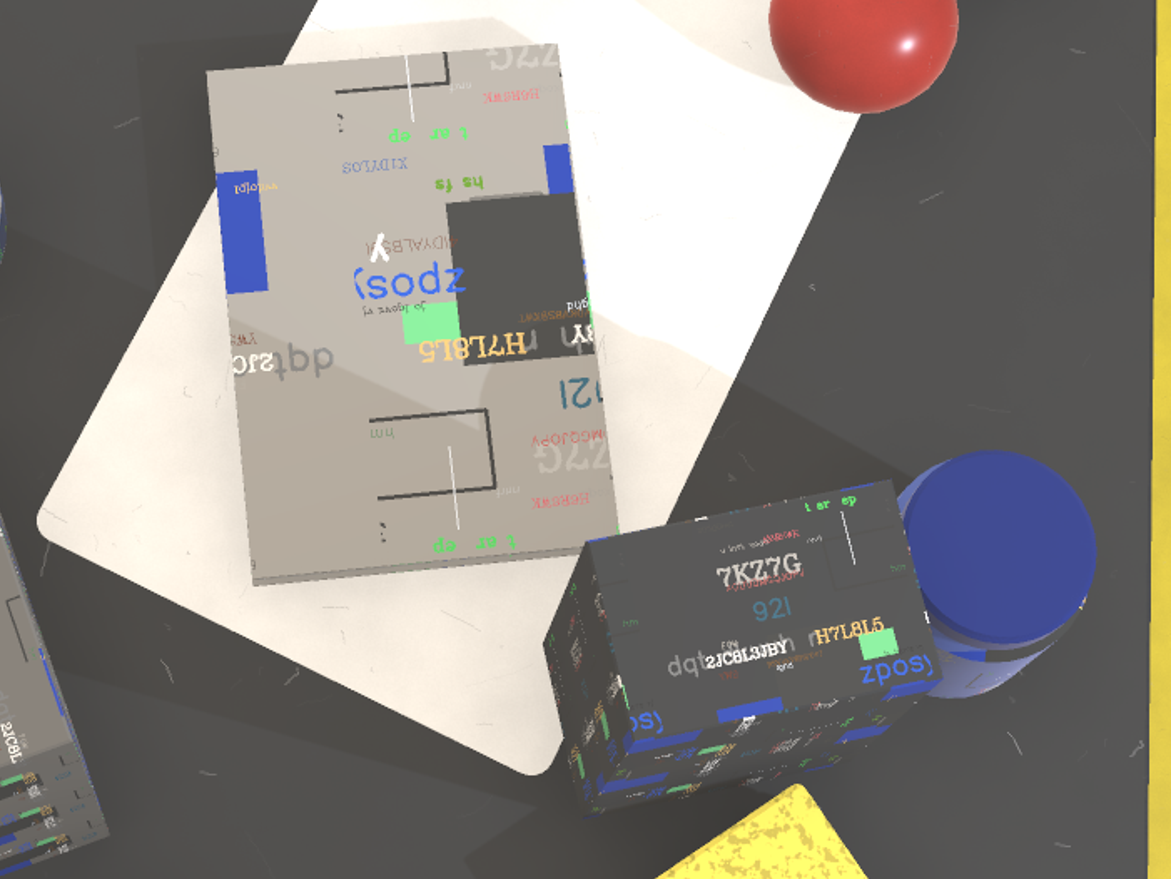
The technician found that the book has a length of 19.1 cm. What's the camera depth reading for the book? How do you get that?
Physical size: about 19.1 cm (your figure)
Edge pixels: (390, 57), (436, 567)
Apparent size = sqrt((436 - 390)^2 + (567 - 57)^2) = 512 px
Focal length: about 3130 px
Depth = focal length * physical size / apparent size = 3130 * 19.1 / 512 = 116.8 cm
